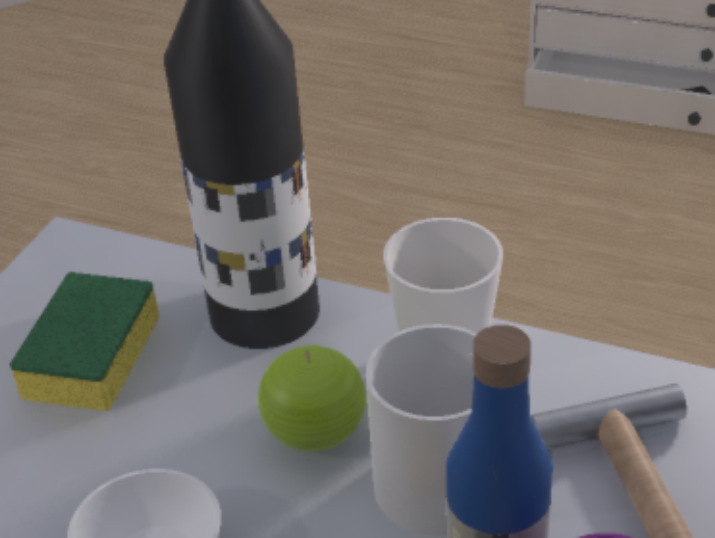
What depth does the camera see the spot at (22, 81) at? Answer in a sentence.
The spot at (22, 81) is at a depth of 3130 millimetres.
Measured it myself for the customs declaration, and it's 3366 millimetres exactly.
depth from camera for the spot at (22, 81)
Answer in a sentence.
The depth of the spot at (22, 81) is 3366 millimetres.
